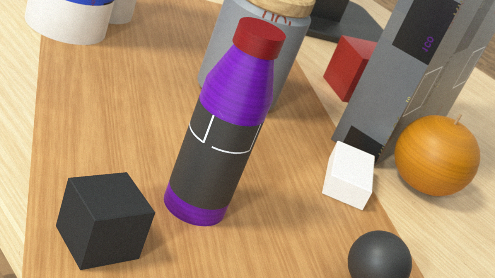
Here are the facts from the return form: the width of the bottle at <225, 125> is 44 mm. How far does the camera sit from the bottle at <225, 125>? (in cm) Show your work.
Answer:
Physical size ≈ 4.4 cm (given)
Endpoints: (194, 110), (258, 133)
Apparent size = √((258 − 194)² + (133 − 110)²) = 68 px
Focal length ≈ 670 px
Depth = focal length × physical size ÷ apparent size = 670 × 4.4 ÷ 68 = 43.4 cm
